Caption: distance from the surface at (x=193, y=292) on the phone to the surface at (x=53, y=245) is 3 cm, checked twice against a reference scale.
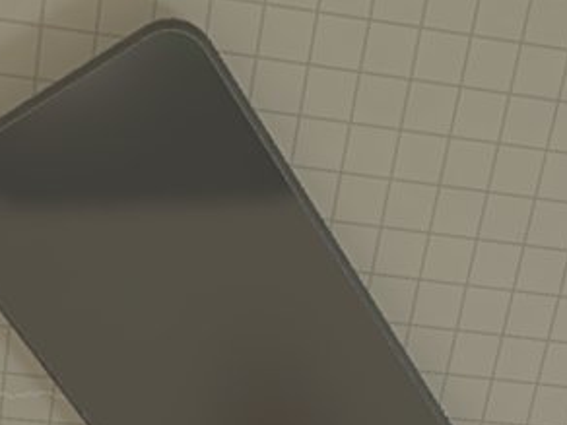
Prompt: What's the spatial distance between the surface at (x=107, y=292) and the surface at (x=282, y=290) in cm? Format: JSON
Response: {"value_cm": 4}

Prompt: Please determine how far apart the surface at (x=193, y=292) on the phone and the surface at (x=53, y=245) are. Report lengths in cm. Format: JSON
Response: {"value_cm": 3}

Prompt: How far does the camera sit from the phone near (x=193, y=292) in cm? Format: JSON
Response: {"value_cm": 20}

